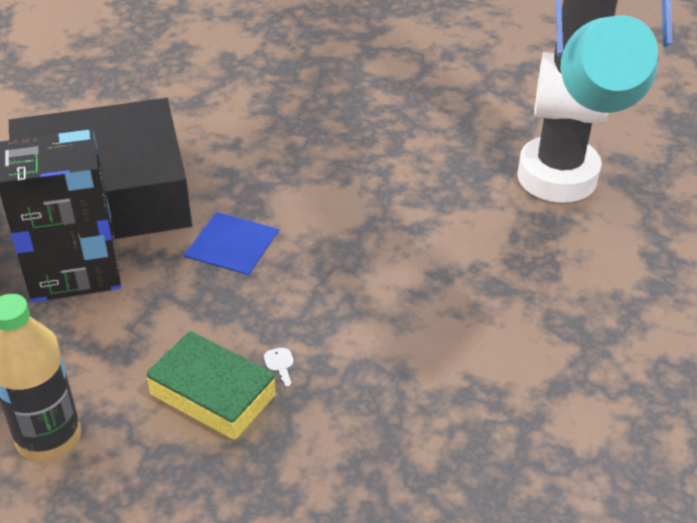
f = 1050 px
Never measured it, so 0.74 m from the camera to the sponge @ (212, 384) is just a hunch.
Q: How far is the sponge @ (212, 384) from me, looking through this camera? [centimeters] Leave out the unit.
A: 97.9
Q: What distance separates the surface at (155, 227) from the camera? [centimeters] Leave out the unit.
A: 117.7
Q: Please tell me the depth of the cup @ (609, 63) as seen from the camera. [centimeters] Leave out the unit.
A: 73.6
